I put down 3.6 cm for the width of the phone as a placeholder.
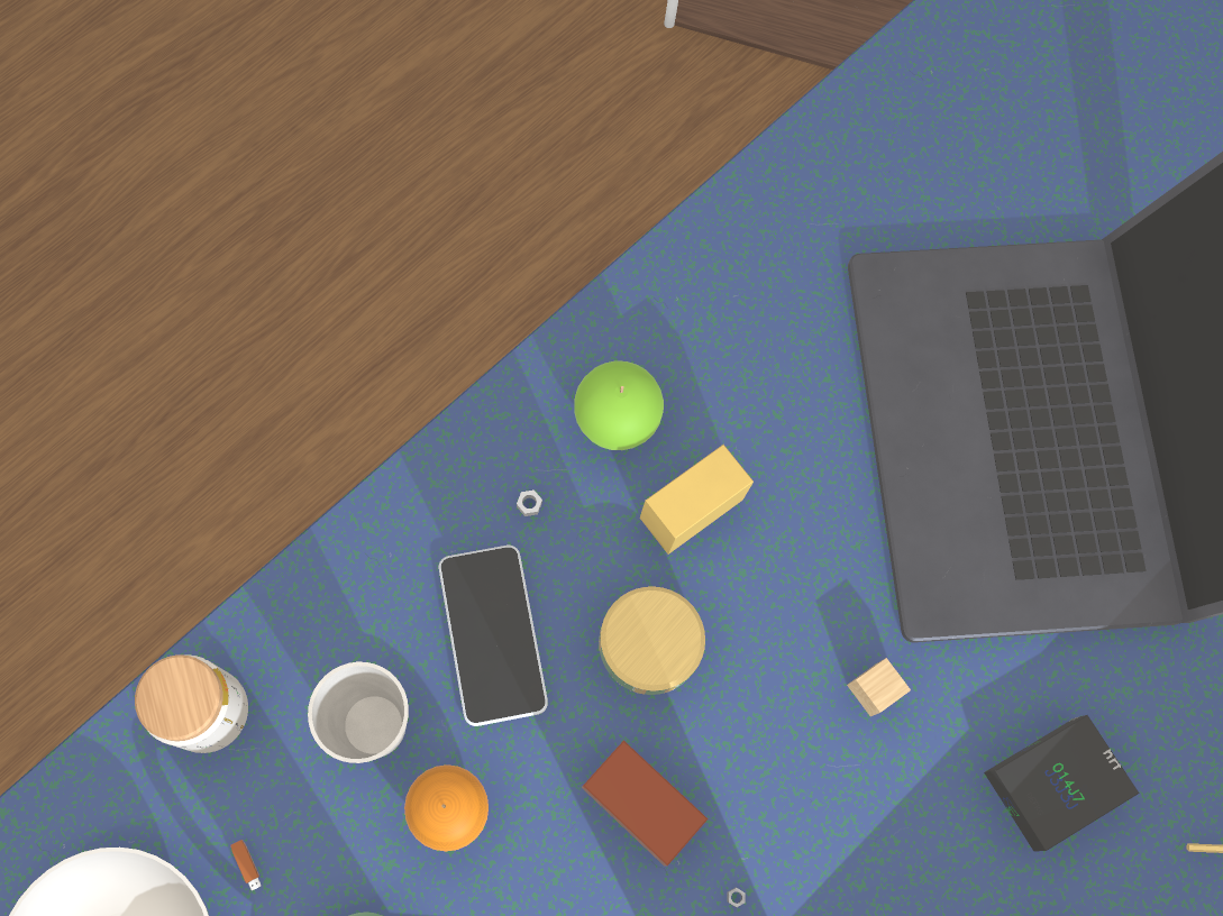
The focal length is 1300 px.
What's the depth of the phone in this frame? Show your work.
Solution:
Real size ≈ 6.9 cm
Endpoints: (452, 643), (533, 628)
Size in the image = √((533 - 452)² + (643 - 628)²) = 82 px
Distance from the camera = focal length · real size / size in the image = 1300 · 6.9 / 82 = 109.4 cm
